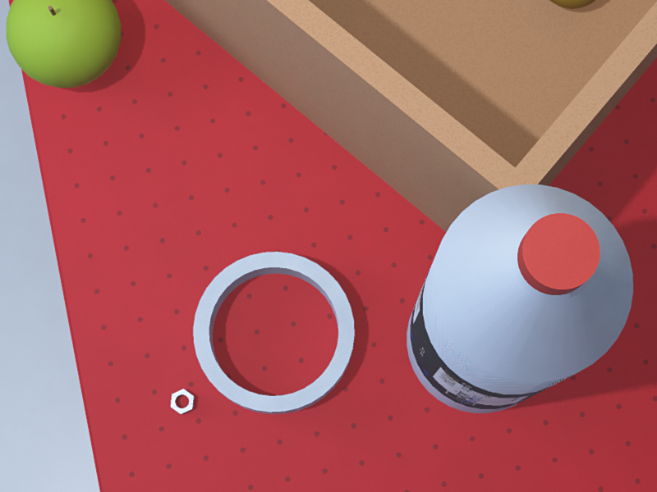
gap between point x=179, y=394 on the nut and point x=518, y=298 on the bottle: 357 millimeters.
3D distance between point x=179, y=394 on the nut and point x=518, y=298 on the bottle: 357 millimeters
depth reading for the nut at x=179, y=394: 940 millimeters
